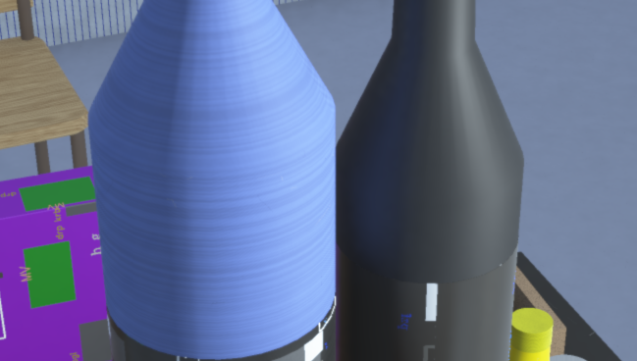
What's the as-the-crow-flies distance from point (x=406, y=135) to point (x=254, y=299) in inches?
3.5

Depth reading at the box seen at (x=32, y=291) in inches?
47.3

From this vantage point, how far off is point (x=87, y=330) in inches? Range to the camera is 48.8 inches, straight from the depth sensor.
48.8

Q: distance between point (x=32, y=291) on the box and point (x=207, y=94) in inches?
30.4

